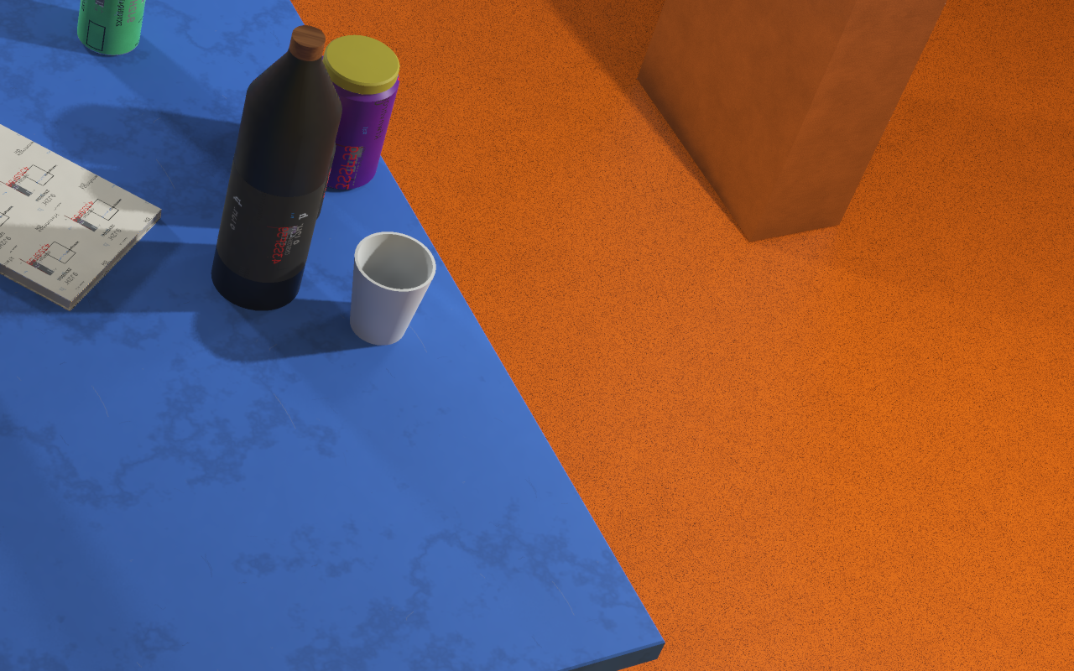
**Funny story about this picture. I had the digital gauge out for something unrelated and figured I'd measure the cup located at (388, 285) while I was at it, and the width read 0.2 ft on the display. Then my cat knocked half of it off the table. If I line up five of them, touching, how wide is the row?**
1 ft

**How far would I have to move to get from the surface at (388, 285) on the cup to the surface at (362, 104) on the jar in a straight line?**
0.5 ft

